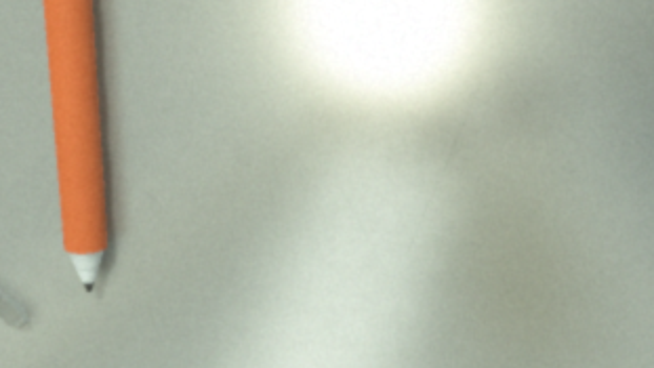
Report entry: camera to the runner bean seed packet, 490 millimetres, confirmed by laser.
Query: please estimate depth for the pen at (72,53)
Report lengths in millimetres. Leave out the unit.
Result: 193
